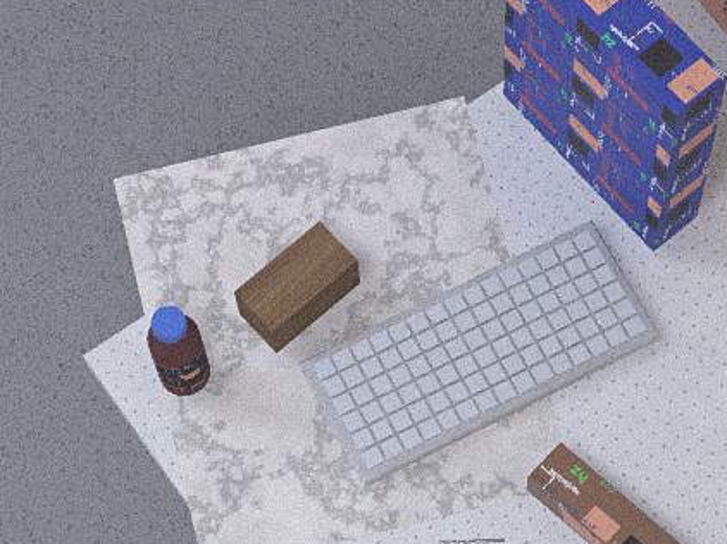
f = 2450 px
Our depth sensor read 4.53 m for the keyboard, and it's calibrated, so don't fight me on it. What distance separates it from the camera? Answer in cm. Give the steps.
Depth = 453.0 cm (given)
So the depth is 453.0 cm.
